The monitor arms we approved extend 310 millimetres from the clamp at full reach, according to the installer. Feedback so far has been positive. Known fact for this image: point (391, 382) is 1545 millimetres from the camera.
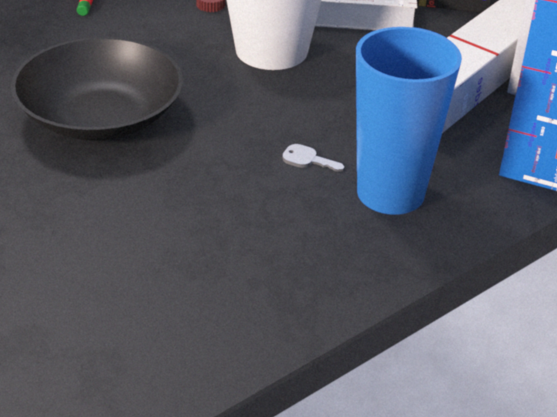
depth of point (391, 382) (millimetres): 1545
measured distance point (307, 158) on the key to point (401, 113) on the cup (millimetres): 107
